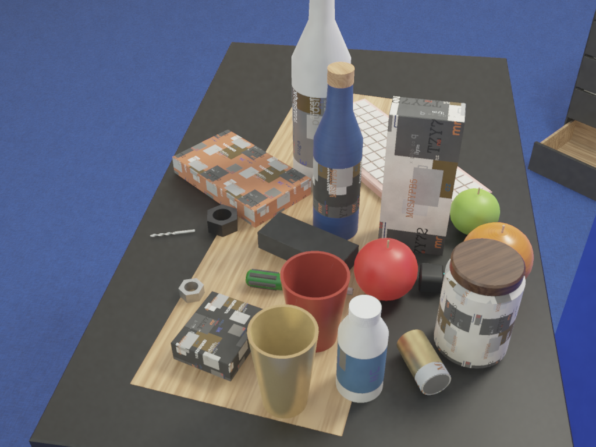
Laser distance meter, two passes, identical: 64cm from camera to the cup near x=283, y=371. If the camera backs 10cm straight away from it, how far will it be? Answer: 74cm.
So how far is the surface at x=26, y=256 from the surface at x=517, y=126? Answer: 153cm.
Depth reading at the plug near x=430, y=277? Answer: 81.8cm.
